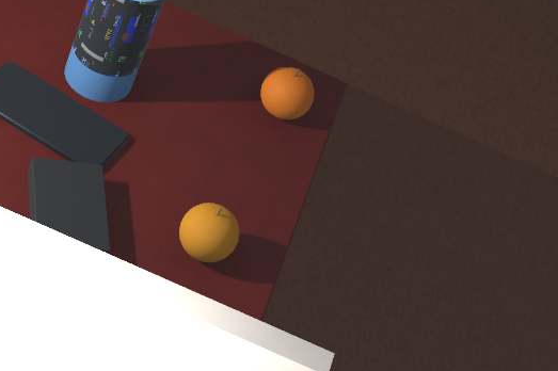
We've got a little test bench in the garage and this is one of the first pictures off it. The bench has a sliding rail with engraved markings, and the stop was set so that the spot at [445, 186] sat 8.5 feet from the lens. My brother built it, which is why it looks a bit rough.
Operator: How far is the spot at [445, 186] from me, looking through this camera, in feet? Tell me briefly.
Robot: That's 8.5 feet.
